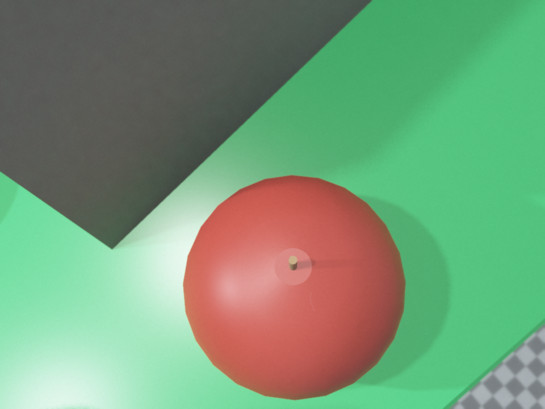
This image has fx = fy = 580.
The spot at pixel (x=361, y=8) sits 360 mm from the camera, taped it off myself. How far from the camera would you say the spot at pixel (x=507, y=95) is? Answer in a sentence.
The scene depth at the spot at pixel (x=507, y=95) is 342 mm.
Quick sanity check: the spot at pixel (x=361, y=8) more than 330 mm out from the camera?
yes
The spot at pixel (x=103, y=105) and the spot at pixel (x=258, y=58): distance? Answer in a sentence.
A string stretched from the spot at pixel (x=103, y=105) to the spot at pixel (x=258, y=58) would measure 101 mm.
